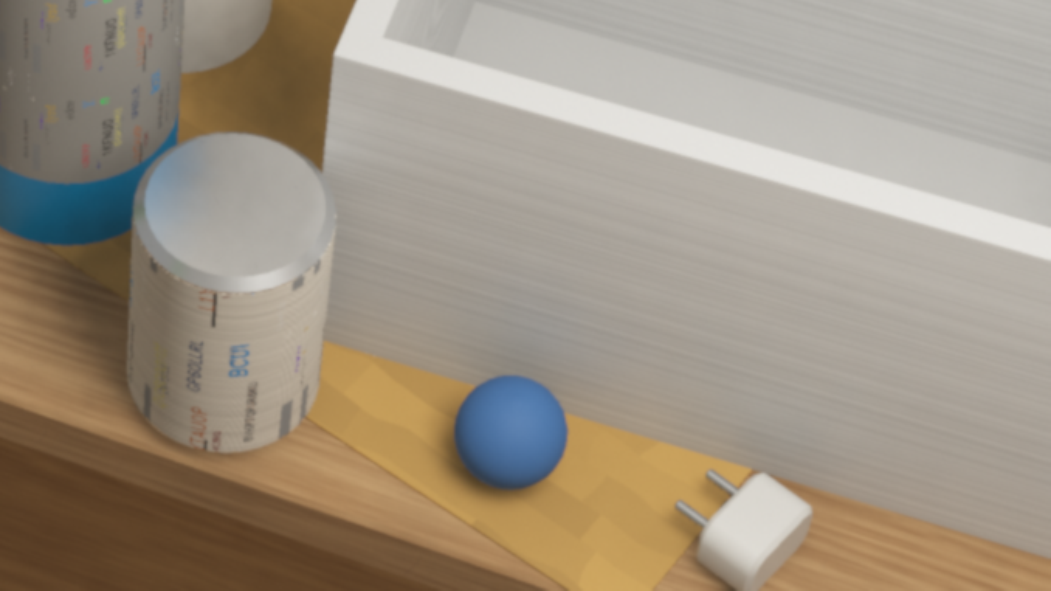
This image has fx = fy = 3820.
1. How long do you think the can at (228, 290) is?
approximately 0.4 feet
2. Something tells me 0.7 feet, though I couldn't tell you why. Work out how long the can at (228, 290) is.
approximately 0.4 feet
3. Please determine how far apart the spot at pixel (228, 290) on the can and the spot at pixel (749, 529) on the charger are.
approximately 0.7 feet
